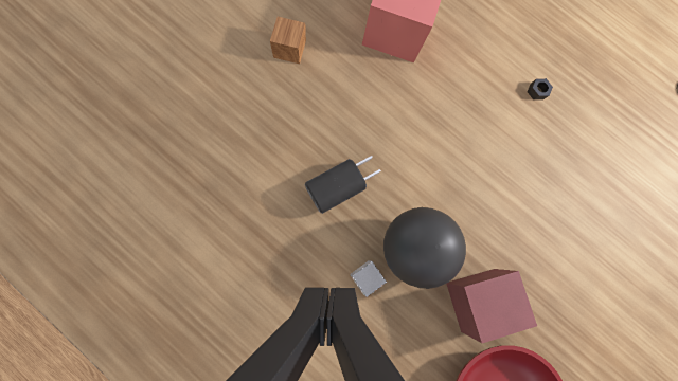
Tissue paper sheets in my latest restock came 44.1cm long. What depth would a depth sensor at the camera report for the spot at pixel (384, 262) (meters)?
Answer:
About 0.264 m.
